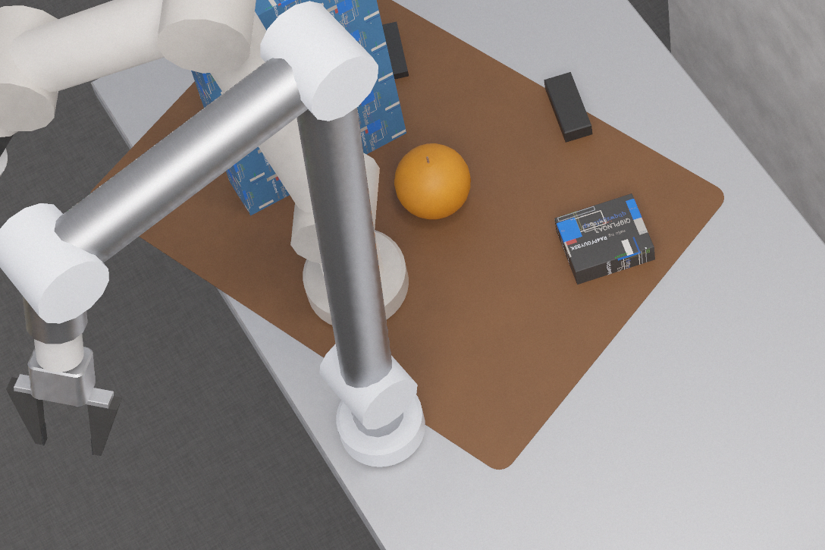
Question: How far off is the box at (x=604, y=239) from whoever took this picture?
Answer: 2.62 m.

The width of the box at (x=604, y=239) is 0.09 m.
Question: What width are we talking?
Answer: 0.09 m.

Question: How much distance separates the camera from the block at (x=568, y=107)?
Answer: 2.72 m.

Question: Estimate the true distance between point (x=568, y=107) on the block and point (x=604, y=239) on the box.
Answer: 0.18 m.

